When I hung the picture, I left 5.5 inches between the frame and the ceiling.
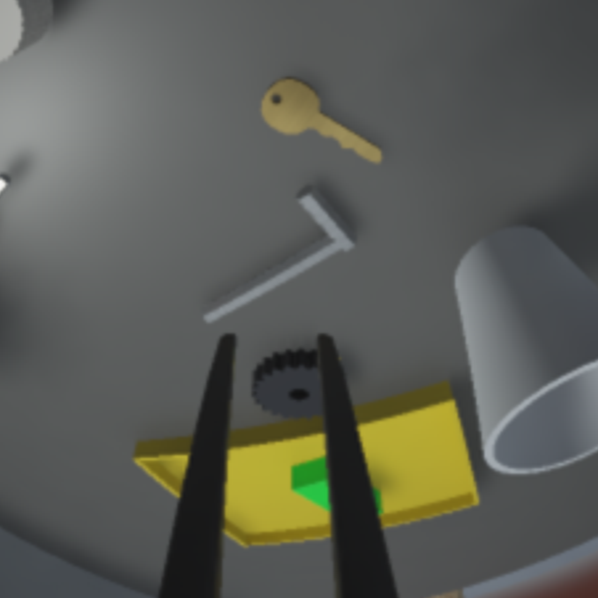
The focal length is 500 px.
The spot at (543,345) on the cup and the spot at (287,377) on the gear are 5.1 inches apart.
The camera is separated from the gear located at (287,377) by 9.7 inches.
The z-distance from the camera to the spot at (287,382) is 9.9 inches.
